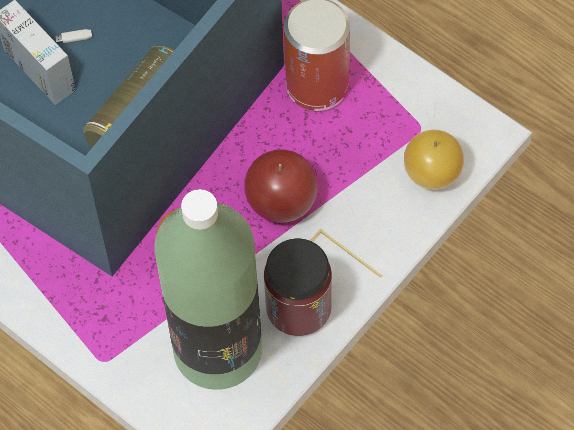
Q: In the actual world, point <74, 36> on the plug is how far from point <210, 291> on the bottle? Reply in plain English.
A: It comes to 0.49 meters.
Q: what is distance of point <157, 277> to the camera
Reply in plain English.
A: Approximately 1.93 meters.
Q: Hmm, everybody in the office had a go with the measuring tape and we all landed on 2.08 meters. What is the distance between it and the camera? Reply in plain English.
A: According to the information above, 2.08 meters.
